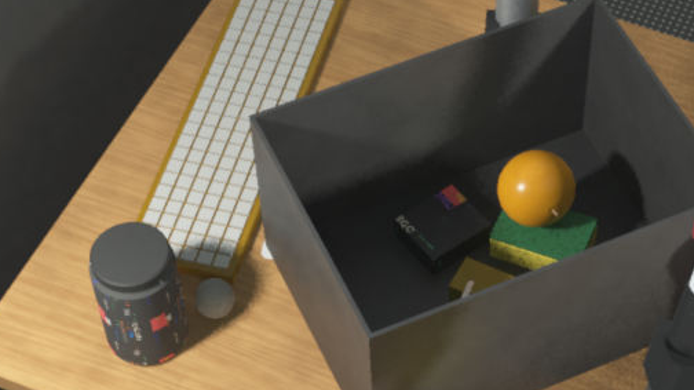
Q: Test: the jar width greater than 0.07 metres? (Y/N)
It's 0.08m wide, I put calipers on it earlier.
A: Y
